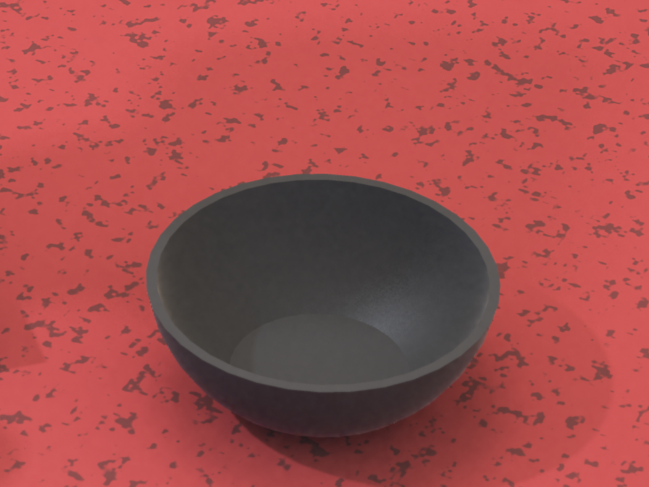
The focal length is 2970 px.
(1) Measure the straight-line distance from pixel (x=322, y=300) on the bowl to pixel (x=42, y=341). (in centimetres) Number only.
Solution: 8.2
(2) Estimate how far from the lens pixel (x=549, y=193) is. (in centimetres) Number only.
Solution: 92.6
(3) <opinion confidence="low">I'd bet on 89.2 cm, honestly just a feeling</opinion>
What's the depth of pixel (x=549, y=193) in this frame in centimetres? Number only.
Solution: 92.6
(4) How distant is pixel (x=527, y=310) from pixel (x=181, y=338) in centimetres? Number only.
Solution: 12.4
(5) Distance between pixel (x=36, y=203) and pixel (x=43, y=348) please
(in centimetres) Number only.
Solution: 7
